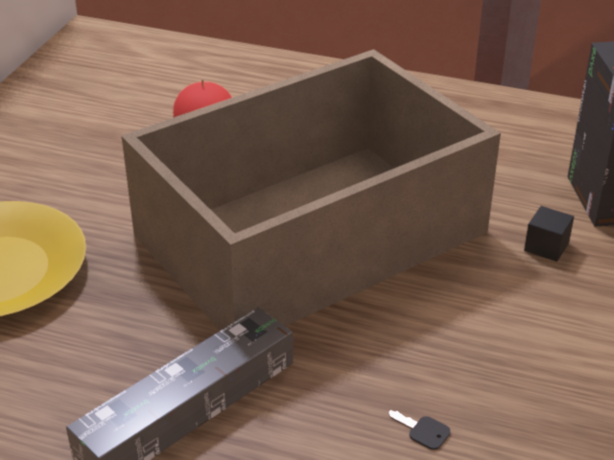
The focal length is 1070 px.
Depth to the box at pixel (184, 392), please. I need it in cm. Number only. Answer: 86.6
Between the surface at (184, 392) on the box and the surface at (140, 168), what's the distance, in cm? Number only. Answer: 24.1
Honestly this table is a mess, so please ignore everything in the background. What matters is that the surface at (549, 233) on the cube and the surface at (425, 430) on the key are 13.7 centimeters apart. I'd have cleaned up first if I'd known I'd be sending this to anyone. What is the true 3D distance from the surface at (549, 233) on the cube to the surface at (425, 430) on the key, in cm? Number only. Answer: 13.7
